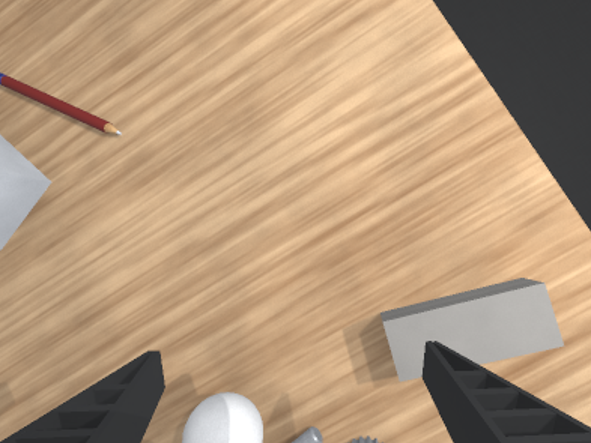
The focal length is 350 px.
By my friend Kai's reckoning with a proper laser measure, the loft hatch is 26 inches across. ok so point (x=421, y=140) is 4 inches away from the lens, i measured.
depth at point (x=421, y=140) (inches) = 4
